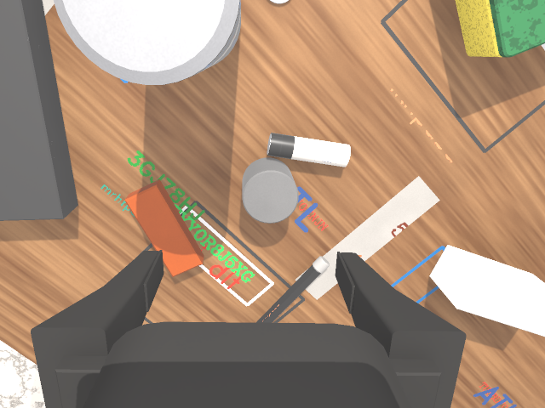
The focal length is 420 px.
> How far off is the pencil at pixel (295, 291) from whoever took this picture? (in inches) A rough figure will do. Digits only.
12
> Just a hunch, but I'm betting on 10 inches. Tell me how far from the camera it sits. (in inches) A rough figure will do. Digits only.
12
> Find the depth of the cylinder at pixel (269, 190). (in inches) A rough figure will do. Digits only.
10
